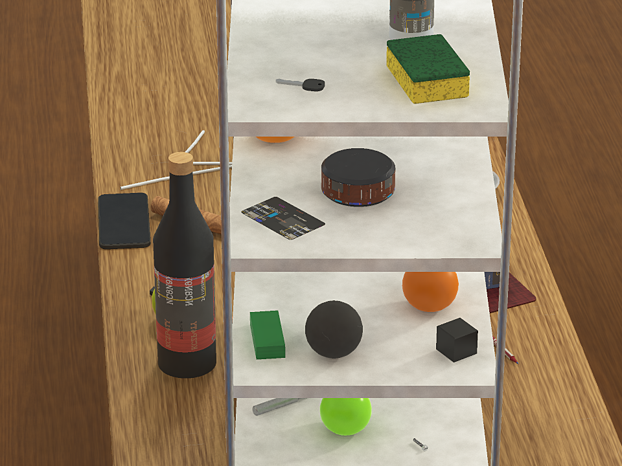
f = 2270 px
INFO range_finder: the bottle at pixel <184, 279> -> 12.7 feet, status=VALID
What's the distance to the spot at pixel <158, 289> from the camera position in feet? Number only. 12.8
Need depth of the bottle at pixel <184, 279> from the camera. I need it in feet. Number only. 12.7
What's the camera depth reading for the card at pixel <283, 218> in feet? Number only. 11.5
